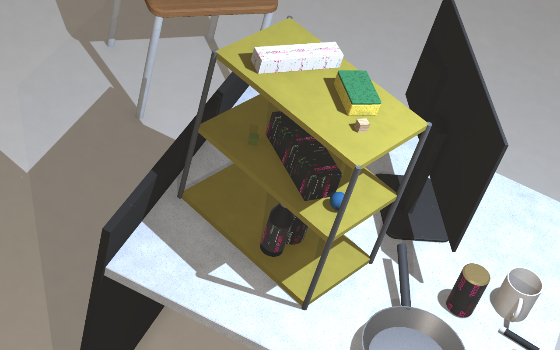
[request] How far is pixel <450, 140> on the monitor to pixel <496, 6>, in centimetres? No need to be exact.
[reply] approximately 241 cm
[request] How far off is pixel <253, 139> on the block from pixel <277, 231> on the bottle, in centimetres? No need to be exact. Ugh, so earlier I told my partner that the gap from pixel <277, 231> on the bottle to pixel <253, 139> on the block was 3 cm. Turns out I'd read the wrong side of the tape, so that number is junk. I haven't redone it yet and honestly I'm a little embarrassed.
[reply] approximately 21 cm
